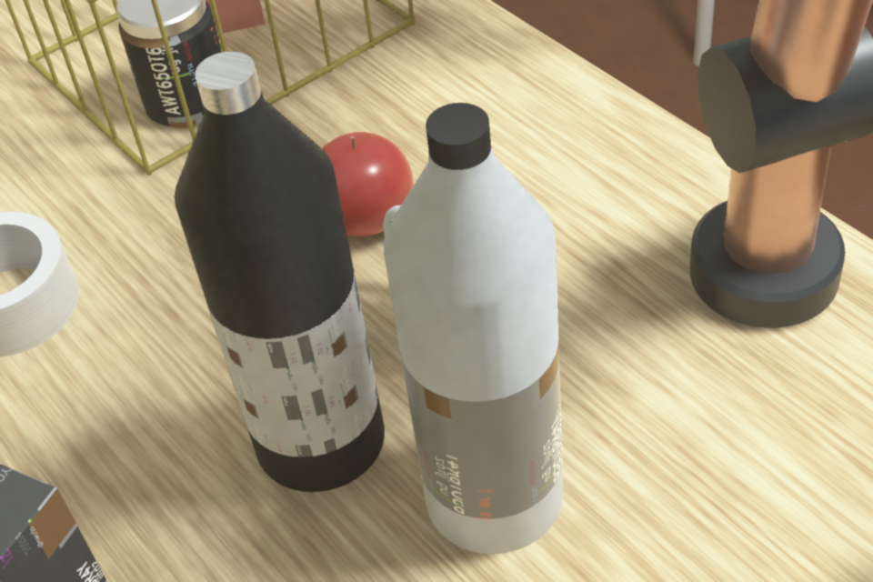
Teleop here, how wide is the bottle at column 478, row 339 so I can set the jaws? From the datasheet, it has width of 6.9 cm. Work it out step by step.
Actual size = 6.9 cm (from the question)
There's nothing to calculate: the width is 6.9 cm.
